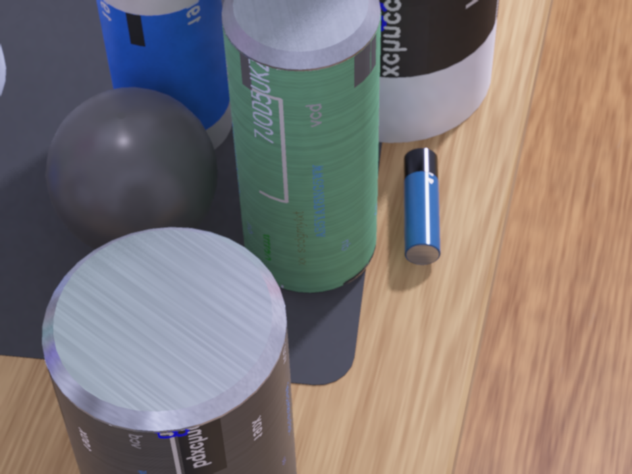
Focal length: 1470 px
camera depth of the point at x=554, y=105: 169 cm
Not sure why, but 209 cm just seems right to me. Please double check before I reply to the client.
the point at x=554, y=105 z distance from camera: 169 cm
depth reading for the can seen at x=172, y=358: 43 cm
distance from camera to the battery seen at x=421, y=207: 59 cm
